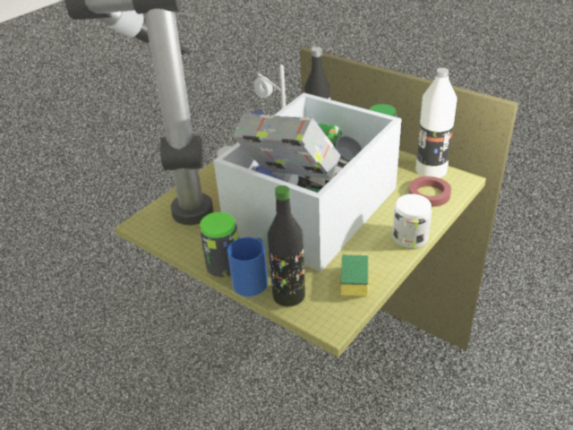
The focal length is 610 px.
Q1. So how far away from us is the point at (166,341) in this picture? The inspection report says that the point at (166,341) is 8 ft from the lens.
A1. According to the information above, 8 ft.

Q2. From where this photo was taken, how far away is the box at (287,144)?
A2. 4.5 ft from the camera.

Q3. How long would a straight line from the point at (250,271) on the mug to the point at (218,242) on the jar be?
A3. I get 0.3 ft.

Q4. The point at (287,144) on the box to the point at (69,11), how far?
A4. Straight line: 2.1 ft.

